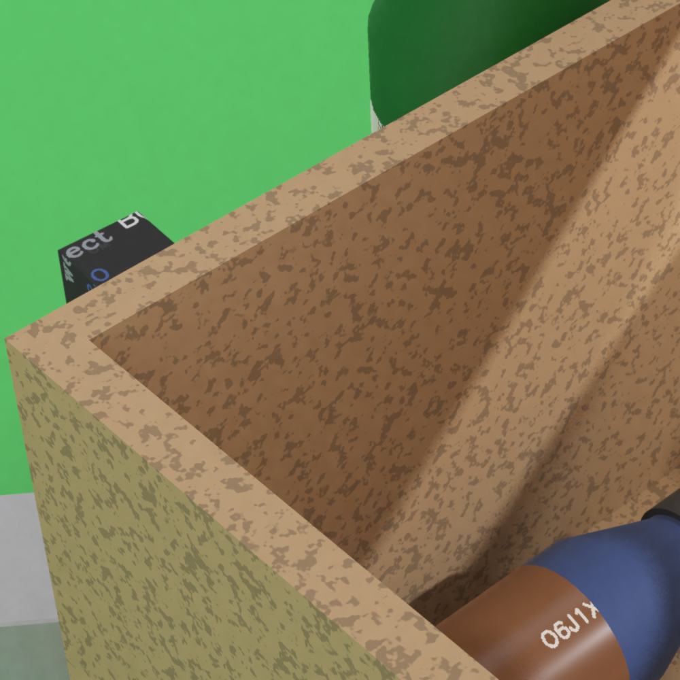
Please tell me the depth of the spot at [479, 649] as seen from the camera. about 0.553 m
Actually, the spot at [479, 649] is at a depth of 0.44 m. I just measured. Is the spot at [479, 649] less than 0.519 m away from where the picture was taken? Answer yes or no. yes
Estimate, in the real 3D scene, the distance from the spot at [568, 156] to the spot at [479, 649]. about 0.097 m
